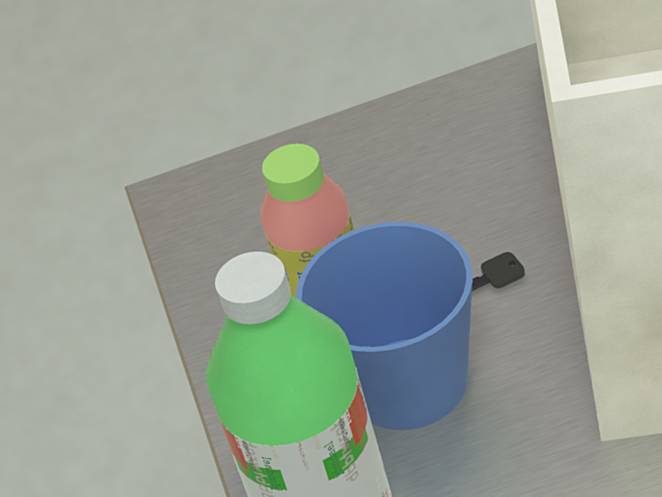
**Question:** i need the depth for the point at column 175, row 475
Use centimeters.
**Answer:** 202.2

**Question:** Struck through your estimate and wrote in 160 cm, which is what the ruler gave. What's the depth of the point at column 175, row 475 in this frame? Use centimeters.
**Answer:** 160

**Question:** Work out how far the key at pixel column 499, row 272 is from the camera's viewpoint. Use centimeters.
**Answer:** 77.4

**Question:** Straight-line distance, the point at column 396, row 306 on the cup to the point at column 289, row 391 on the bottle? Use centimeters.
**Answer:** 14.7

